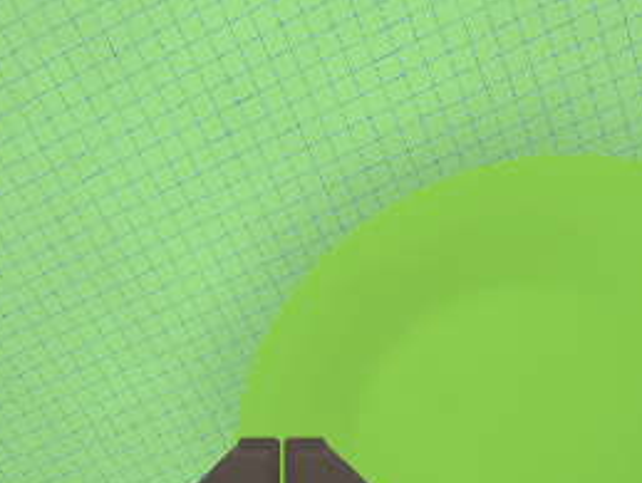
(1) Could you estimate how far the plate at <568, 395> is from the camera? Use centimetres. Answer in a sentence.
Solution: The range from the camera to the plate at <568, 395> is 23.9 cm.
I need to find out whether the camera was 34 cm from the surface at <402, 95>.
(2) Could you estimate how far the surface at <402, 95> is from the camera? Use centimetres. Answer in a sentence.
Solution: The range from the camera to the surface at <402, 95> is 22.3 cm.
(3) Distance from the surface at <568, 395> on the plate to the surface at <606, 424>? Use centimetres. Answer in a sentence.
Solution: The 3D distance between the surface at <568, 395> on the plate and the surface at <606, 424> comes to 2.1 cm.
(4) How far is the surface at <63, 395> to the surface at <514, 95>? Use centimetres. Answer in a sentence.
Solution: In the real scene, the surface at <63, 395> and the surface at <514, 95> are separated by 20.8 cm, point to point.
